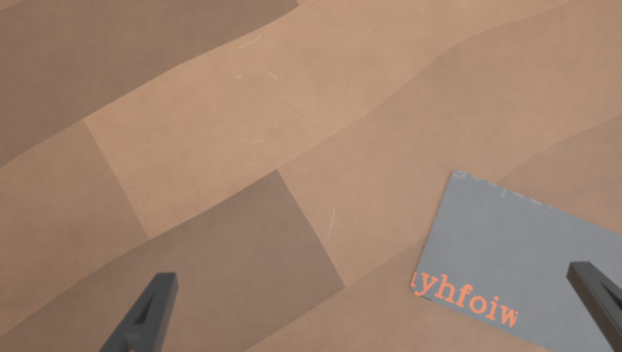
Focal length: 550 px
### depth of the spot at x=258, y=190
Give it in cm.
22.3

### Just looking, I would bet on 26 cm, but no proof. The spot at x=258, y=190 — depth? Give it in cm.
22.3

